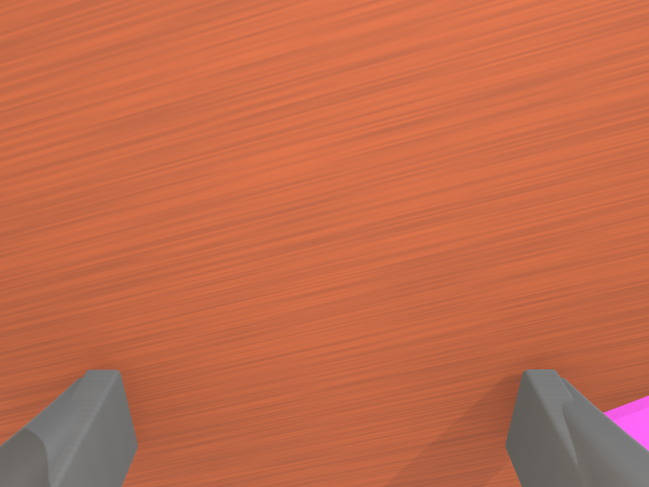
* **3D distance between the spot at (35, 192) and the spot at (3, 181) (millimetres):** 4
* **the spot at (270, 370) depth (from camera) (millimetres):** 84
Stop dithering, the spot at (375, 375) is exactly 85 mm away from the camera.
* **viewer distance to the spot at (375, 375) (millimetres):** 85
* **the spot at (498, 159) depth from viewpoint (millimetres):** 68
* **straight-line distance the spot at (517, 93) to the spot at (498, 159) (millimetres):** 9
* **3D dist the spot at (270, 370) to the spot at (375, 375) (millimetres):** 18
